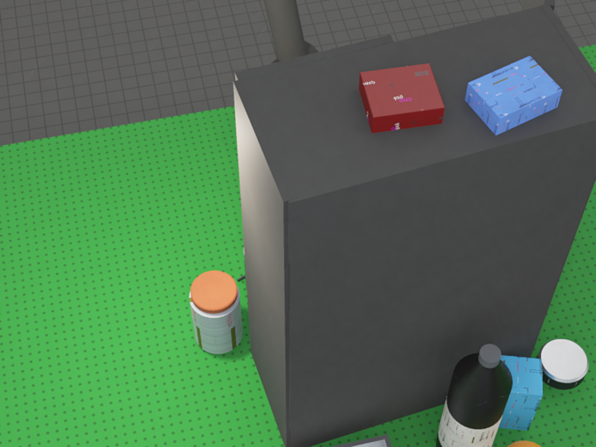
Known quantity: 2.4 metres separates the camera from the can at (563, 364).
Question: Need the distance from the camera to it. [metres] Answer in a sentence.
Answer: Measured from the camera, the can at (563, 364) is 2.4 metres away.

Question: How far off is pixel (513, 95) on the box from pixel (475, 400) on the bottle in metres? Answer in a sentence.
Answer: Between pixel (475, 400) on the bottle and pixel (513, 95) on the box, the distance is 0.65 metres.

